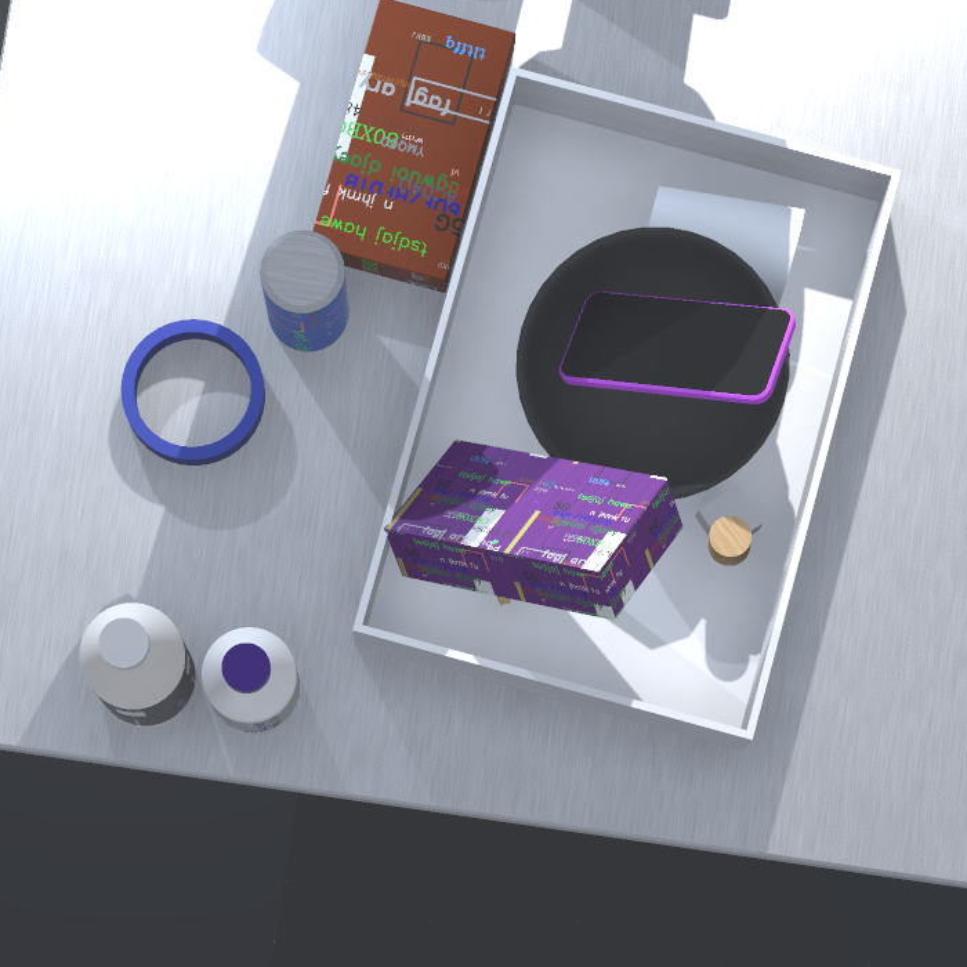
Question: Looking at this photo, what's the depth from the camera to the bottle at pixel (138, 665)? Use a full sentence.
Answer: Relative to the camera, the bottle at pixel (138, 665) sits at a depth of 2.29m.

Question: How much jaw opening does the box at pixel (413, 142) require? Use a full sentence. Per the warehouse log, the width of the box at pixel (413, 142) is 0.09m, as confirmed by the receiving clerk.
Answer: The width across the box at pixel (413, 142) works out to 0.09m.

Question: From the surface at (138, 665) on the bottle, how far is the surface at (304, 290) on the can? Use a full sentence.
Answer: Measured in 3D, the distance from the surface at (138, 665) on the bottle to the surface at (304, 290) on the can is 0.26m.

